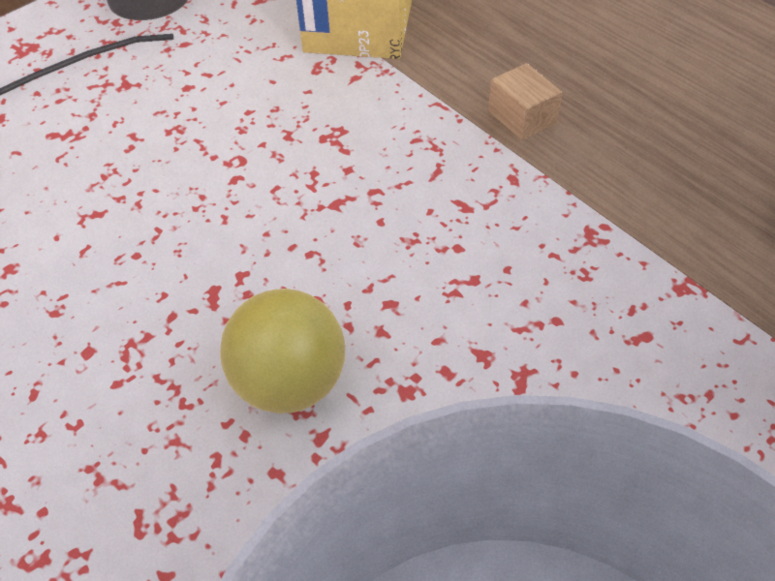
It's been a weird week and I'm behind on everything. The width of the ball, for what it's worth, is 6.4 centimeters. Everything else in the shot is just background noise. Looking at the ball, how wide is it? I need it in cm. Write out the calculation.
Real size = 6.4 cm (given)
Answer: 6.4 cm
